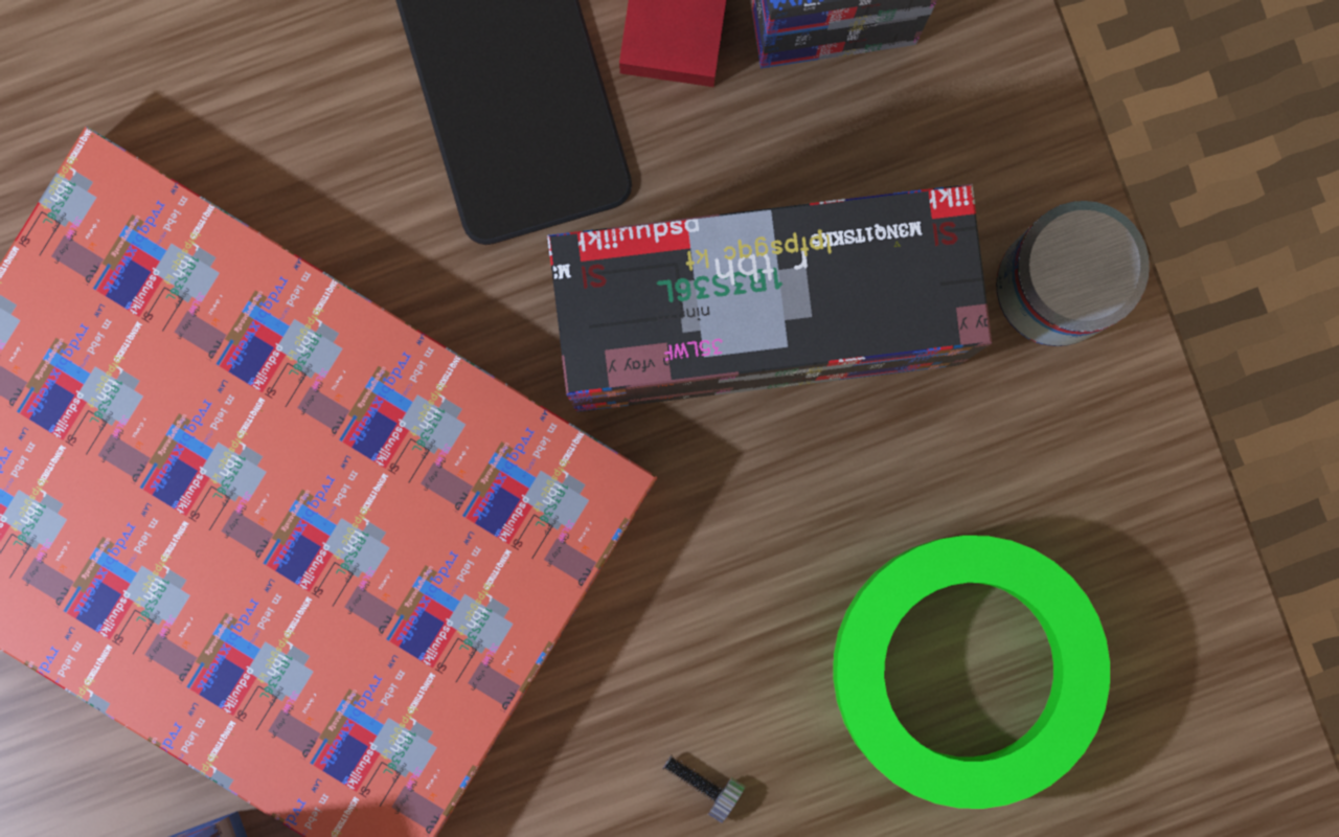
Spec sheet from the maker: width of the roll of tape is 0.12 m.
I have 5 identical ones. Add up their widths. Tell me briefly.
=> That would be 0.6 m.
